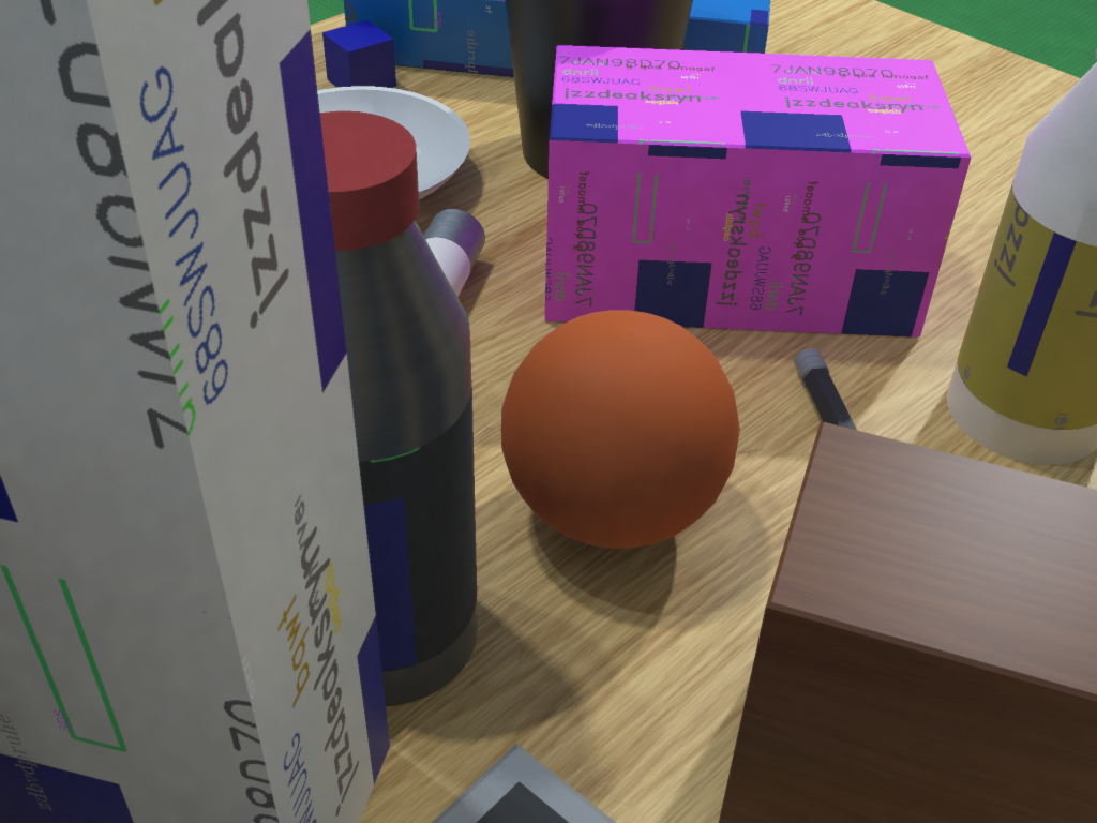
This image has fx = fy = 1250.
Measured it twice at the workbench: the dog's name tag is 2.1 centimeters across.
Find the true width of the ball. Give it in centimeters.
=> 6.4
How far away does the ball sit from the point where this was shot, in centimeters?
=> 31.9
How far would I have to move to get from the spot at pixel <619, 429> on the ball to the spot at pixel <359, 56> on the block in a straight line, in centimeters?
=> 29.4
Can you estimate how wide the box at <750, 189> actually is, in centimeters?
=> 13.1
